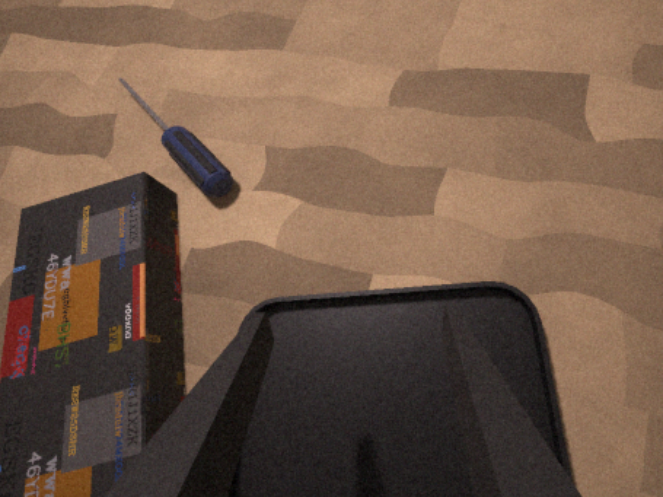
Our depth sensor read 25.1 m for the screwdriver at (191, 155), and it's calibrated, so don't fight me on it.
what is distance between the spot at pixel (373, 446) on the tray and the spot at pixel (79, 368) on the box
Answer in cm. 16 cm.
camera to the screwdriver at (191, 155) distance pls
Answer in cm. About 25.1 cm, going by the photo. Is 25.1 m a typo?
